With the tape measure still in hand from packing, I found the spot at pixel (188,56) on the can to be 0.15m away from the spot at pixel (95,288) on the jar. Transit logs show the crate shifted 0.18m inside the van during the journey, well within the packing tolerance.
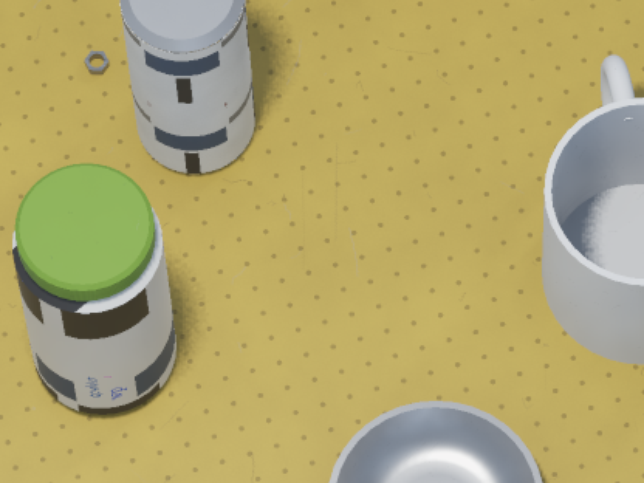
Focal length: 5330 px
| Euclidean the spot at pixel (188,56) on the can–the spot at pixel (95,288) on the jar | 0.15m |
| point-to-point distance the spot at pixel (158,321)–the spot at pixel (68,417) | 0.11m |
